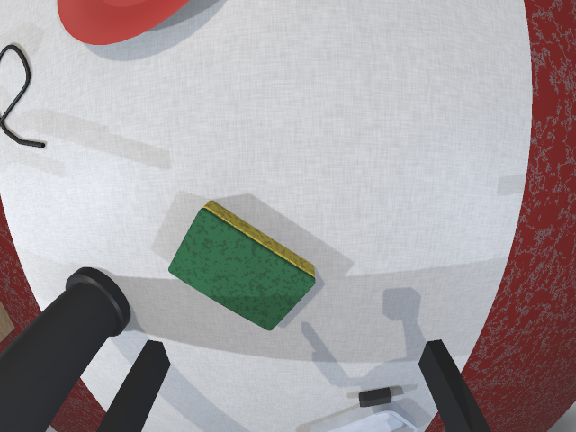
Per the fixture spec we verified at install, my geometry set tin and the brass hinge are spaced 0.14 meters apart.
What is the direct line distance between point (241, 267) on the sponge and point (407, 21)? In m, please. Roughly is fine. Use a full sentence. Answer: From point (241, 267) on the sponge to point (407, 21) it is 0.24 meters.
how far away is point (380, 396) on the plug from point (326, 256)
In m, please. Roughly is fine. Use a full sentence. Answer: The Euclidean distance from point (380, 396) on the plug to point (326, 256) measures 0.22 meters.
